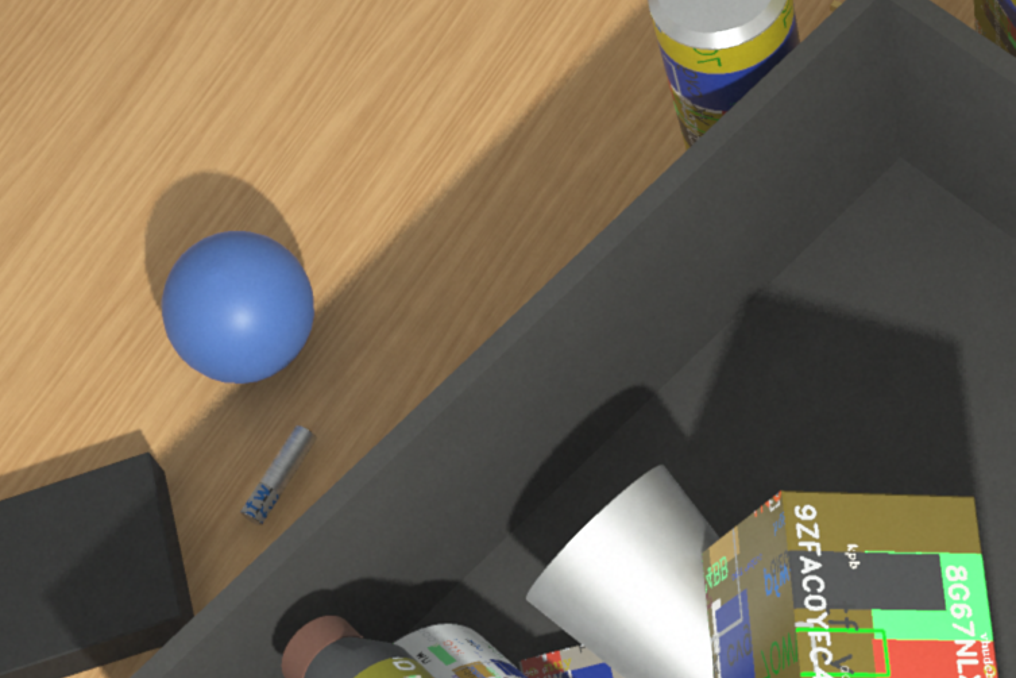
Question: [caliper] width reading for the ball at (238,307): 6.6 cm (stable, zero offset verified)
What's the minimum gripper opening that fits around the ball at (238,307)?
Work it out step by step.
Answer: Actual span = 6.6 cm (your figure)
No estimate is needed, so the answer is 6.6 cm.
